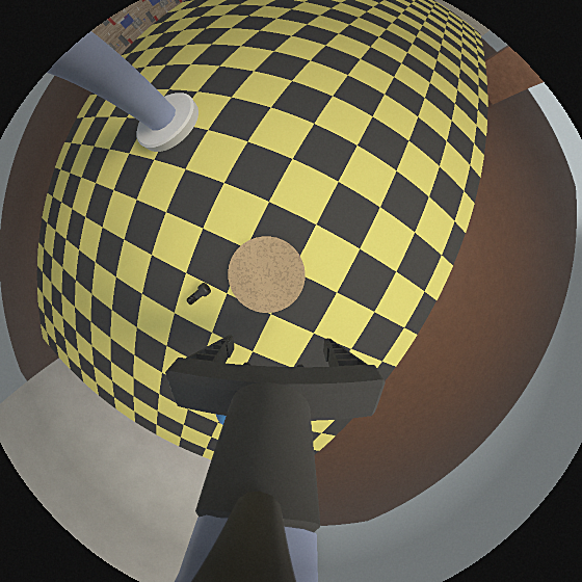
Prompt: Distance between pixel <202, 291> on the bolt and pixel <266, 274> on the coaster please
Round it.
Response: My estimate is 8 centimetres.

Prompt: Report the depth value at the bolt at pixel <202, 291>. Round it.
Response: Depth: 22 centimetres.

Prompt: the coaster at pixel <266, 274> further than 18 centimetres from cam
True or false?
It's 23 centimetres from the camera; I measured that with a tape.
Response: True

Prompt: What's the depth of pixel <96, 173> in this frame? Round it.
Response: That's 18 centimetres.

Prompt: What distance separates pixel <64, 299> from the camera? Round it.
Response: The camera is 23 centimetres from pixel <64, 299>.

